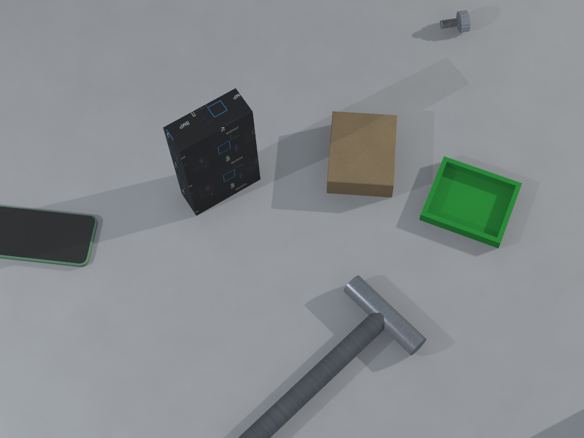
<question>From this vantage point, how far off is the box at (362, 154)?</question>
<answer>Approximately 1.216 m.</answer>
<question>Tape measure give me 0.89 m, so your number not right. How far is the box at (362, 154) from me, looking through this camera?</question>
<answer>0.89 m.</answer>
